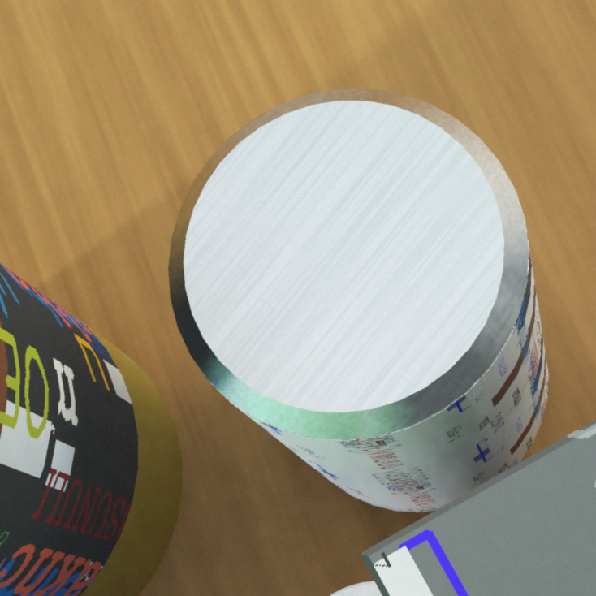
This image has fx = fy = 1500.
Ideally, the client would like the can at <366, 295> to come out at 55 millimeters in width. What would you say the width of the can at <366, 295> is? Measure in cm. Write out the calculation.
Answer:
Depth ≈ 26.9 cm
Opposite edges: (179, 331), (533, 277)
Span in pixels = sqrt((533 - 179)^2 + (331 - 277)^2) = 358 px
Actual span = depth * span in pixels / focal length = 26.9 * 358 / 1500 = 6.4 cm
